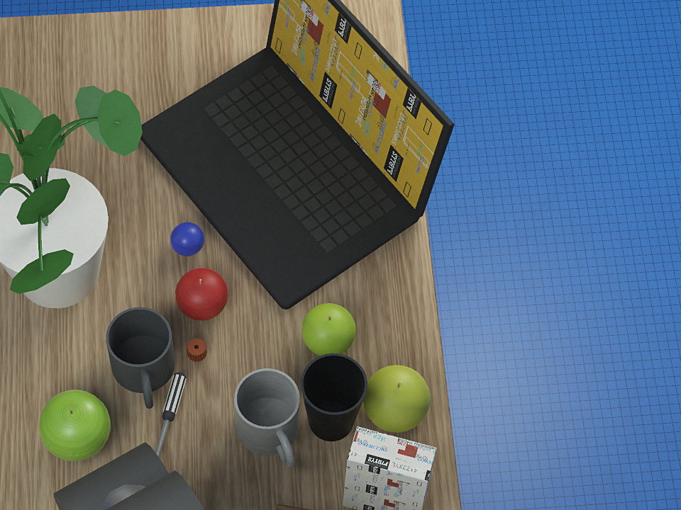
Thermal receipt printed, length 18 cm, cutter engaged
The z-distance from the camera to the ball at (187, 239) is 223 cm.
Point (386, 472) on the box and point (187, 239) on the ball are 43 cm apart.
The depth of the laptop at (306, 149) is 233 cm.
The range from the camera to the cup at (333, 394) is 217 cm.
